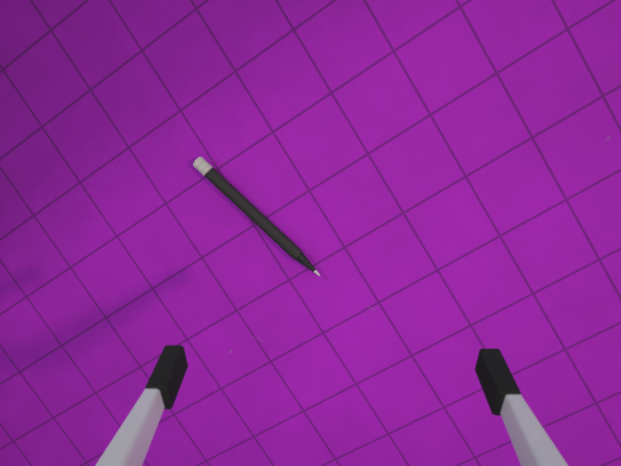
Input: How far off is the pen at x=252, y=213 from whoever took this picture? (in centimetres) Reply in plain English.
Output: 30.7 cm.
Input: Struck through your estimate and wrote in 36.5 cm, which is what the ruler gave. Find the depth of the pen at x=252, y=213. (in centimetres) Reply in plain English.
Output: The camera is 36.5 cm from the pen at x=252, y=213.
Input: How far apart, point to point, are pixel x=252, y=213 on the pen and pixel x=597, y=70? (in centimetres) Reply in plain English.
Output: 30 cm
